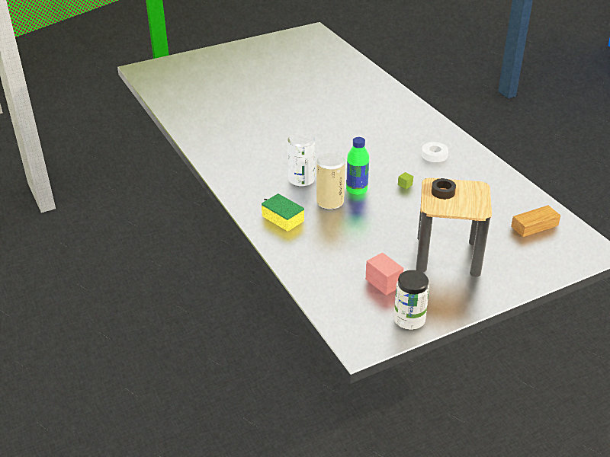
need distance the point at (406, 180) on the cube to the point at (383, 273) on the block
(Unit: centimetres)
approx. 39 centimeters
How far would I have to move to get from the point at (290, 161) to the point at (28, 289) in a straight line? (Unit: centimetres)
approx. 140 centimeters
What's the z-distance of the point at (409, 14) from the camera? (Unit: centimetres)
approx. 486 centimeters
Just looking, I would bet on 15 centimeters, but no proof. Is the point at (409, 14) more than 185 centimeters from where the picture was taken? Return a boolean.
true
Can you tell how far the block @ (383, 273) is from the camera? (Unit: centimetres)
approx. 168 centimeters
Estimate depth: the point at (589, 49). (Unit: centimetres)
approx. 446 centimeters
